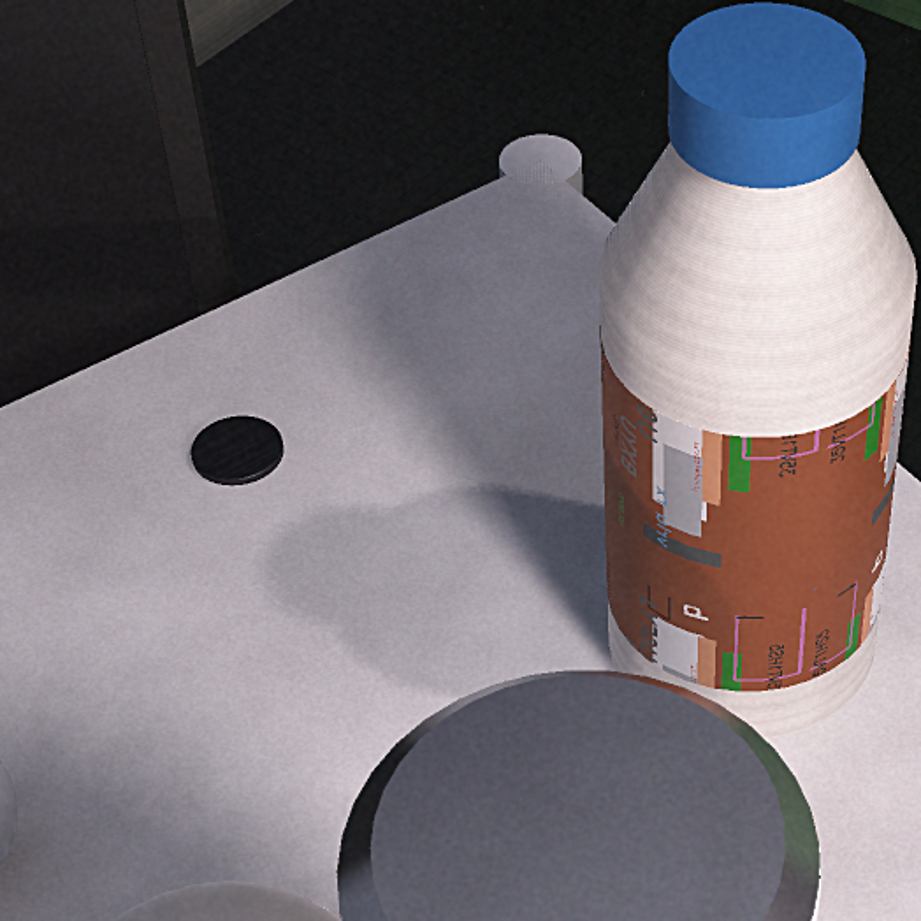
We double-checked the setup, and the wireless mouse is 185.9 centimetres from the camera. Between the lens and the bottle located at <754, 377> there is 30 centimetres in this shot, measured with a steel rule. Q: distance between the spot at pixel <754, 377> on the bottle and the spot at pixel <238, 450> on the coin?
about 13.7 centimetres
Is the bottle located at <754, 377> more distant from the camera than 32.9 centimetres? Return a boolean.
false
